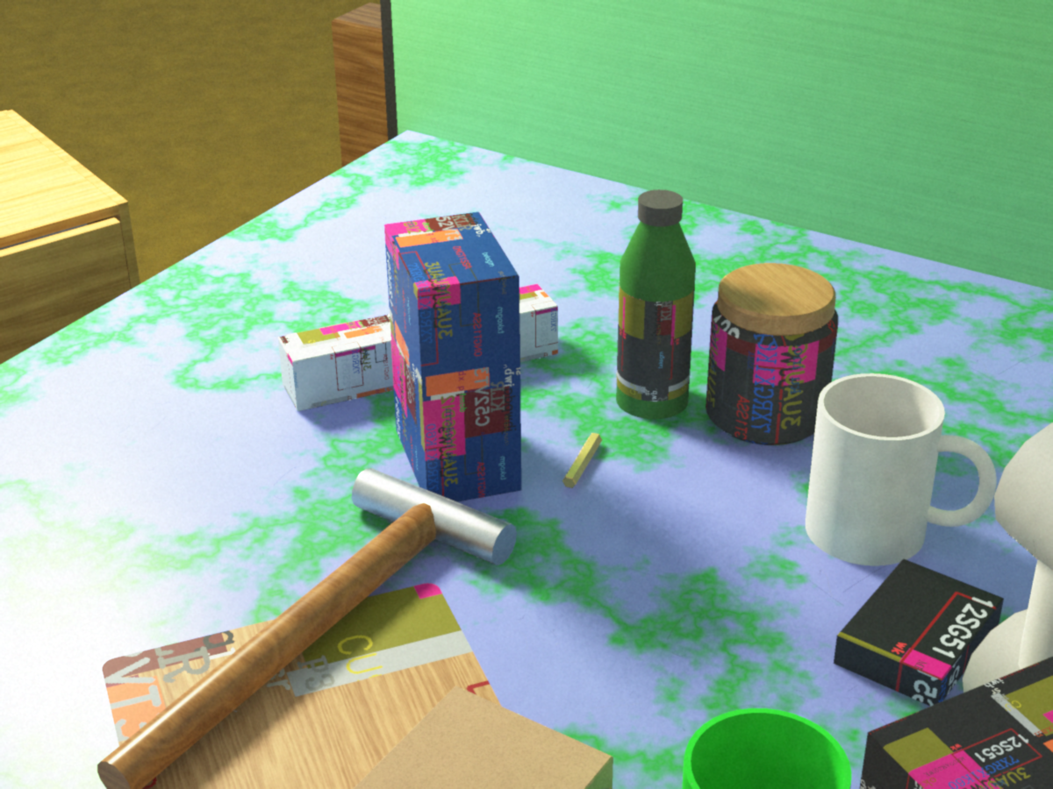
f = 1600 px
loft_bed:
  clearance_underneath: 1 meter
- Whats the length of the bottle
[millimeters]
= 164
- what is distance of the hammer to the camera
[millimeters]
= 911
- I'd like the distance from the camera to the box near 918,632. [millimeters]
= 897
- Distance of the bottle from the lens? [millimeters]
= 1080
